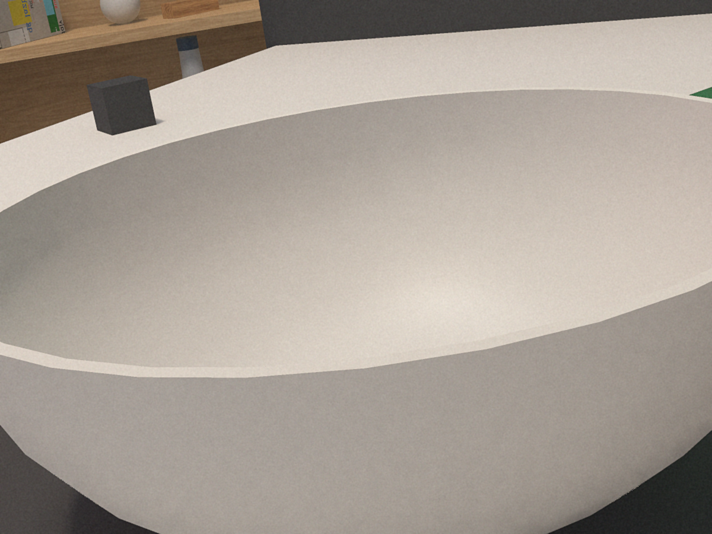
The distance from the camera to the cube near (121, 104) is 67 centimeters.
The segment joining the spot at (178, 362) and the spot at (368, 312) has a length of 6 centimeters.
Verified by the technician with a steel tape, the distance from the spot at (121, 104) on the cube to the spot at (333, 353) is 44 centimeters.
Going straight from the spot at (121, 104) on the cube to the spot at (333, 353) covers 44 centimeters.
